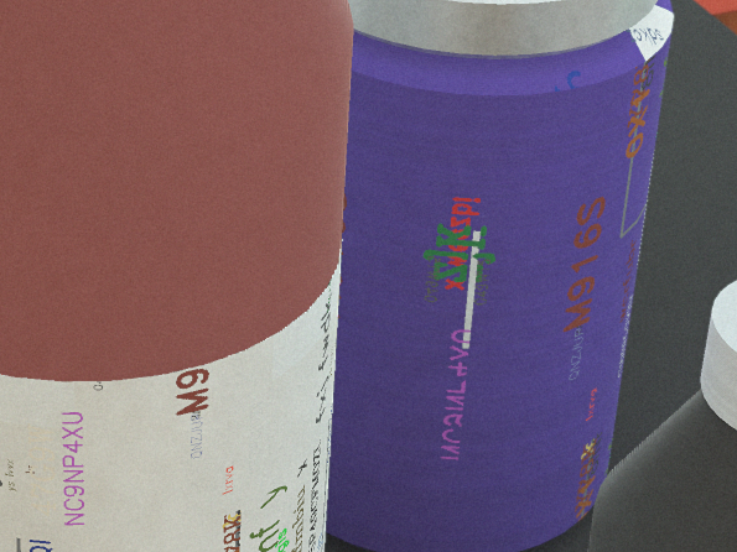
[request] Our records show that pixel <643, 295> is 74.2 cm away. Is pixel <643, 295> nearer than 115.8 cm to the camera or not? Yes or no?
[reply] yes
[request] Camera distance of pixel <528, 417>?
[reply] approximately 58.8 cm
